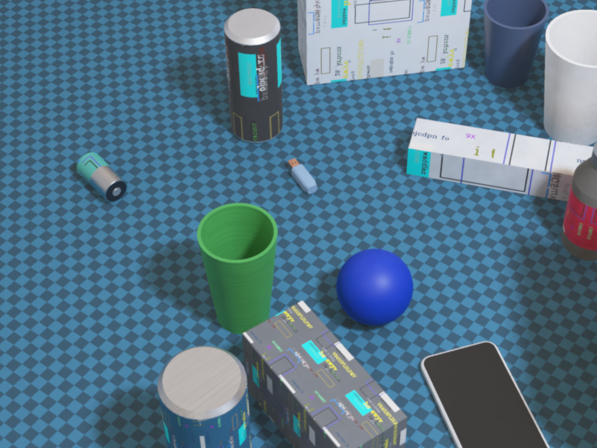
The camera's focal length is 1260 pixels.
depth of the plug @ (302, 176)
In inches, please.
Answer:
48.1
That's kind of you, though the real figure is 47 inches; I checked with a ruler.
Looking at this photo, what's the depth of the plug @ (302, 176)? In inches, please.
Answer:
47
